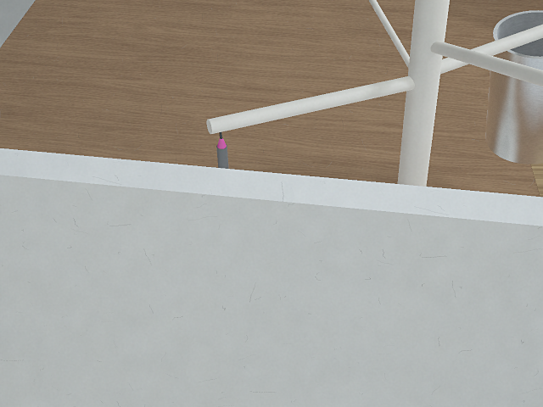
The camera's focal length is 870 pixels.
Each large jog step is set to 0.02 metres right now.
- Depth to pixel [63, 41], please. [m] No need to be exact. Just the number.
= 1.09
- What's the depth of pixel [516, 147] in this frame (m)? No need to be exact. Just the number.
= 0.75
